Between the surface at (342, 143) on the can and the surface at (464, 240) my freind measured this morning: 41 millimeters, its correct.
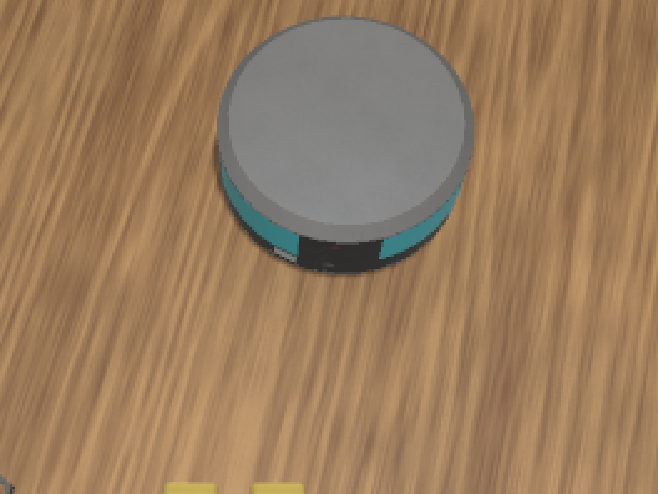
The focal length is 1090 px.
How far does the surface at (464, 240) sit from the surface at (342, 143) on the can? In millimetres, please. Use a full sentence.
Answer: The 3D distance between the surface at (342, 143) on the can and the surface at (464, 240) comes to 41 millimeters.
